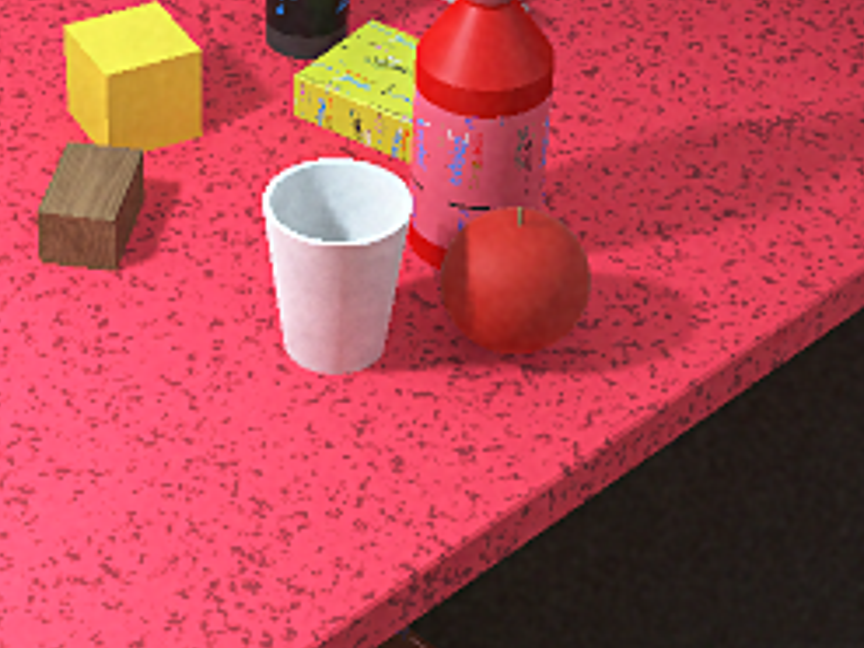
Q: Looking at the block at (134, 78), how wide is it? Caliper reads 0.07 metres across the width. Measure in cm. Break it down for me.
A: True span ≈ 7.0 cm, as given
No estimate is needed, so the answer is 7.0 cm.
